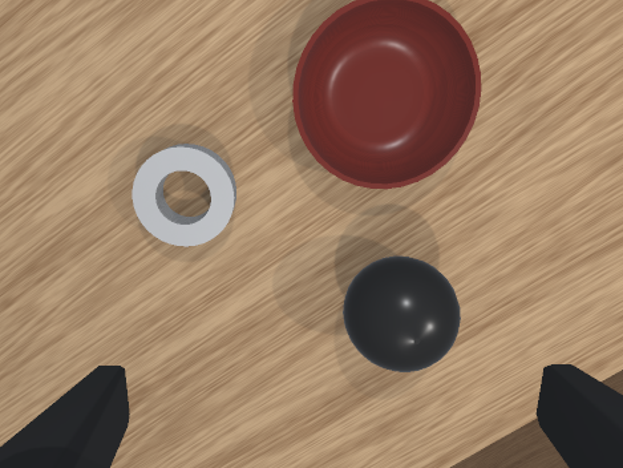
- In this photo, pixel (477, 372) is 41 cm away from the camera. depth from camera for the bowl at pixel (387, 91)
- 33.2 cm
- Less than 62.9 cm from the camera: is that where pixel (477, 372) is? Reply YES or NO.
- YES
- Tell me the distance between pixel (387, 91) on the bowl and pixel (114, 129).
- 19.9 cm
